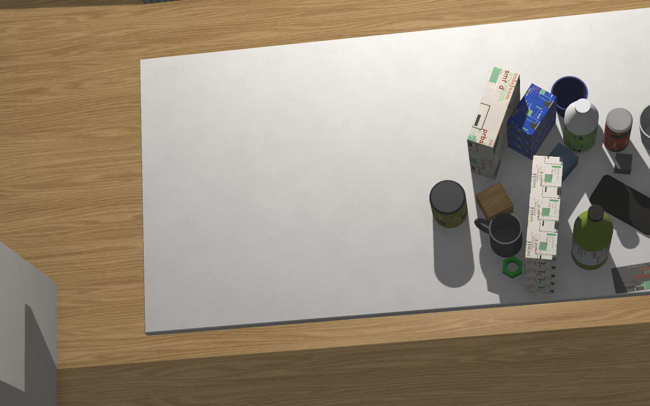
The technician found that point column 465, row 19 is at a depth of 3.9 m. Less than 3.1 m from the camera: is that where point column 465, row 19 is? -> no
